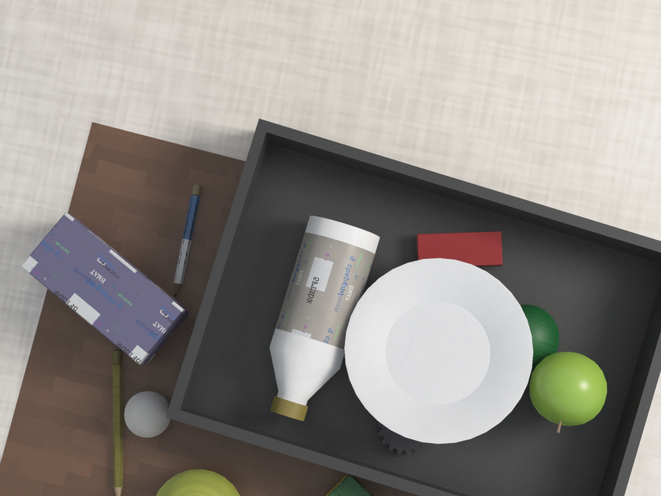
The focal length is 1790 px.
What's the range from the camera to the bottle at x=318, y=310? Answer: about 1.49 metres
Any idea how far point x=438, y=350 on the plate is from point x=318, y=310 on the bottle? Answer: about 0.11 metres
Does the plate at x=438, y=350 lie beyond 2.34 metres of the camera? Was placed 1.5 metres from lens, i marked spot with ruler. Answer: no
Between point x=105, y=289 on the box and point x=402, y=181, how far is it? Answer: about 0.27 metres
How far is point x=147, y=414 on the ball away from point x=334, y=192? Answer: about 0.25 metres
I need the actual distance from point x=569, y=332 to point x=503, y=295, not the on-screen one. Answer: about 0.09 metres
